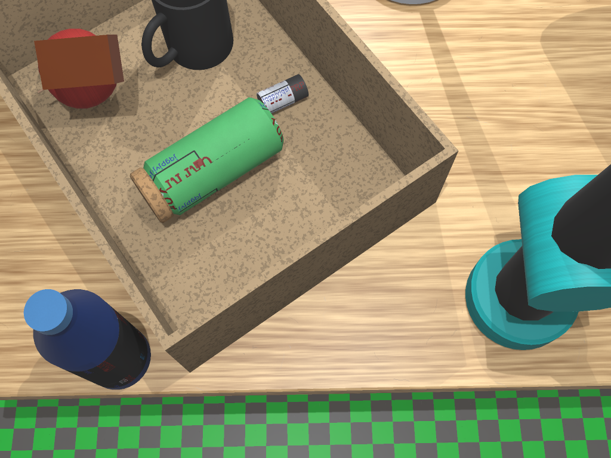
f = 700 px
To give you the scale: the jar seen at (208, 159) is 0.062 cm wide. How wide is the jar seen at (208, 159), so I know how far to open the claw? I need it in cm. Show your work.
0.062 cm can't be right, so I'll go by the picture.
Depth: about 68.9 cm
Endpoints: (192, 131), (226, 185)
Size in the image = sqrt((226 - 192)^2 + (185 - 131)^2) = 64 px
Actual size = depth * size in the image / focal length = 68.9 * 64 / 700 = 6.3 cm
